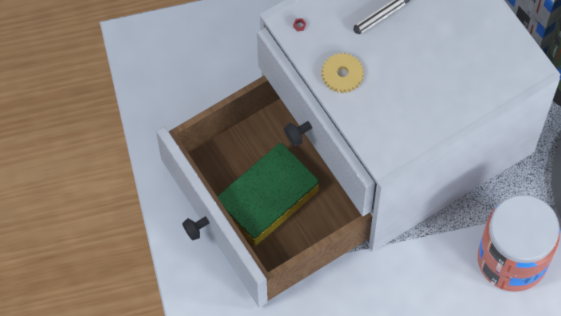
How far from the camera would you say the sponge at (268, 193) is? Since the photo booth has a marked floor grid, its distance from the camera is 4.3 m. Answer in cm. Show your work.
Distance from the camera ≈ 430.0 cm, as given
Answer: 430.0 cm
